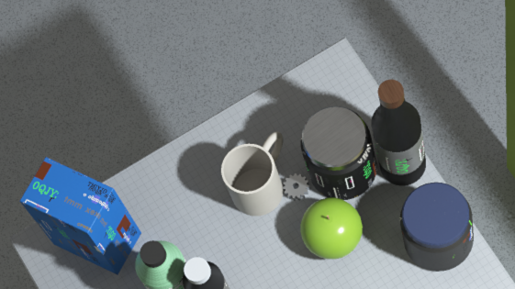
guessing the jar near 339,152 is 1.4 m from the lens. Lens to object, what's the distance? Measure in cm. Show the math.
Real span ~ 8.4 cm
Edges: (305, 161), (372, 144)
Span in the image = sqrt((372 - 305)**2 + (161 - 144)**2) = 69 px
Focal length ~ 1710 px
Distance from the camera = focal length * real span / span in the image = 1710 * 8.4 / 69 = 208.2 cm
